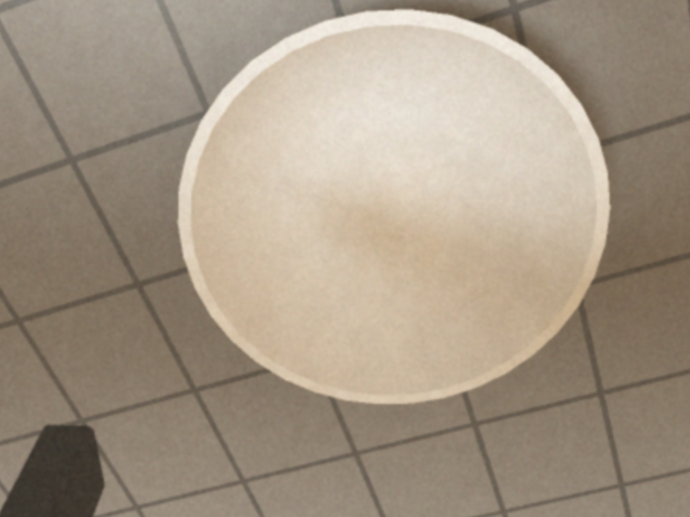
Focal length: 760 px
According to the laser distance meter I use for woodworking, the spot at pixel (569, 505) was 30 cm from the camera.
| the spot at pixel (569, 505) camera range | 30 cm |
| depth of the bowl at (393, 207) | 23.8 cm |
